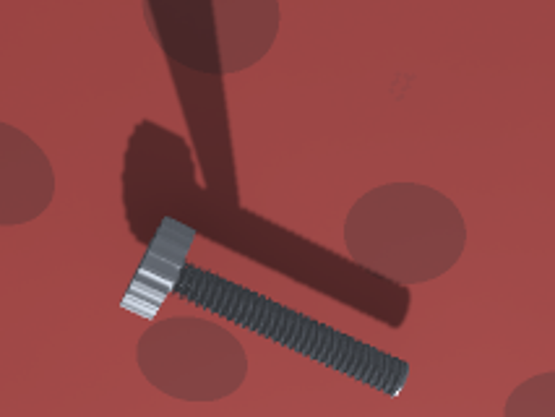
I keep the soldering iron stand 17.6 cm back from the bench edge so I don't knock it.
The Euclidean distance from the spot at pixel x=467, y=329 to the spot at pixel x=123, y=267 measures 5.5 cm.
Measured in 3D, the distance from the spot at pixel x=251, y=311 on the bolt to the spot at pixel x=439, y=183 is 3.3 cm.
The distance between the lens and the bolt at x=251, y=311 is 14.6 cm.
